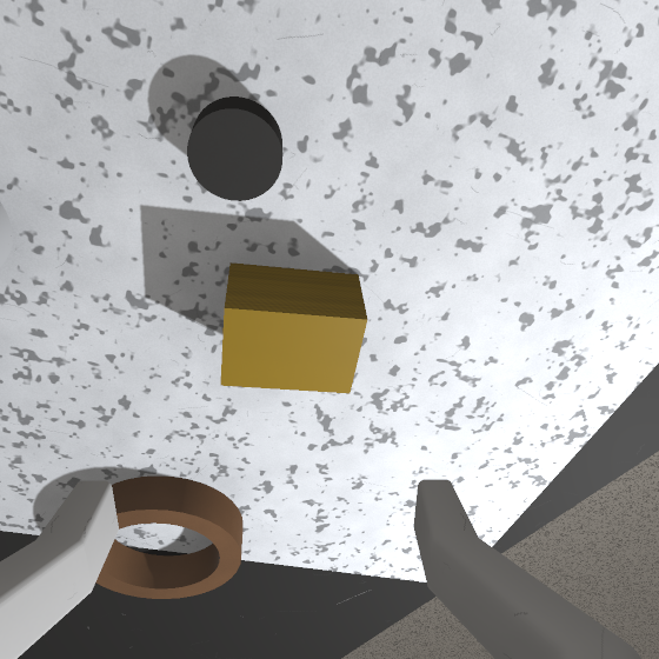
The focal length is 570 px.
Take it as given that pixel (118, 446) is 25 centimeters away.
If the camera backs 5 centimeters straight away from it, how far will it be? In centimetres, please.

30 centimeters

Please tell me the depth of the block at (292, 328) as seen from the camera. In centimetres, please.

18.3 centimeters

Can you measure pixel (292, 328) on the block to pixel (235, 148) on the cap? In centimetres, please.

5.7 centimeters

